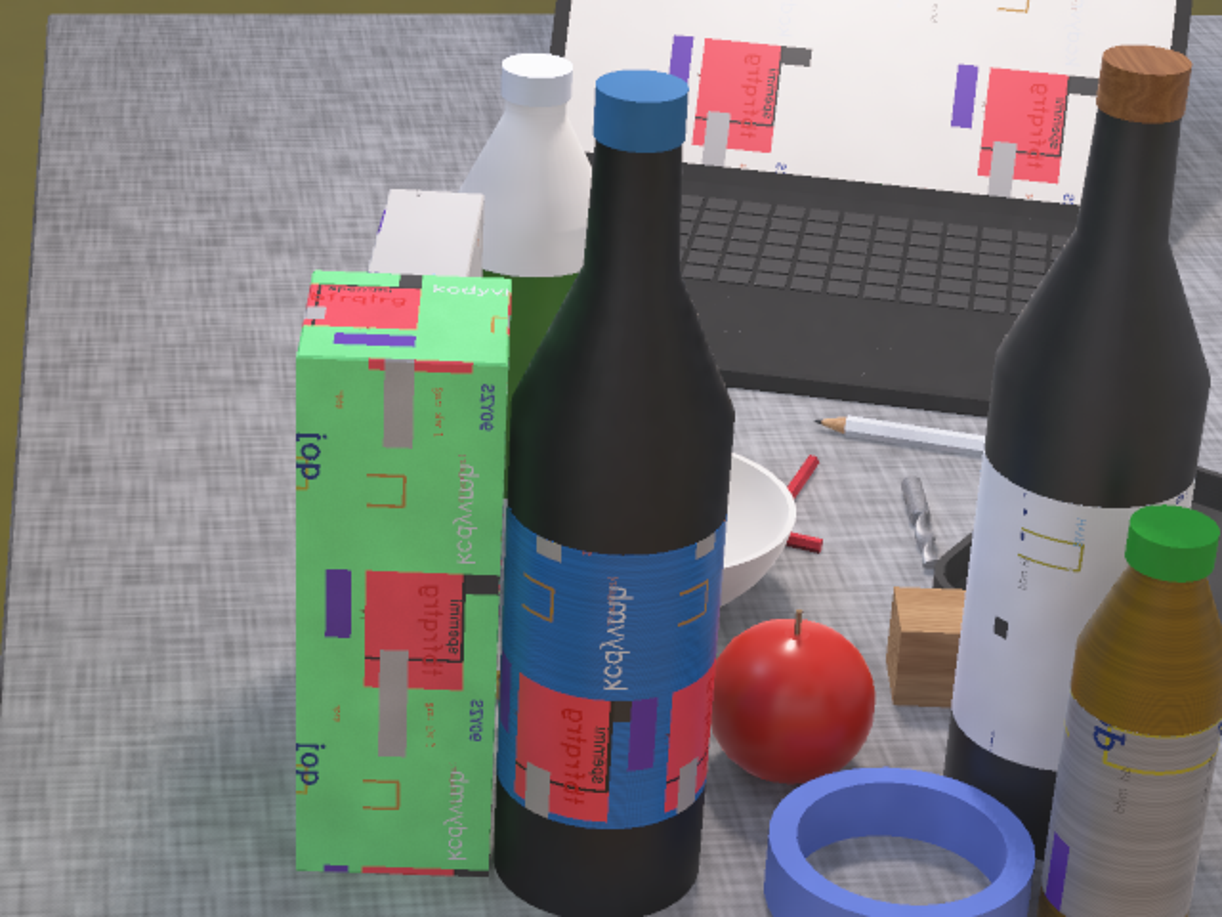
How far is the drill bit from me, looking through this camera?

1285mm.

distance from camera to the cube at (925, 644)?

1149mm.

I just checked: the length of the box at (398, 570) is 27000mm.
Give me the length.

That 27000mm doesn't fit this picture. I'd estimate 217mm.

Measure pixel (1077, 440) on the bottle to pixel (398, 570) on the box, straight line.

238mm.

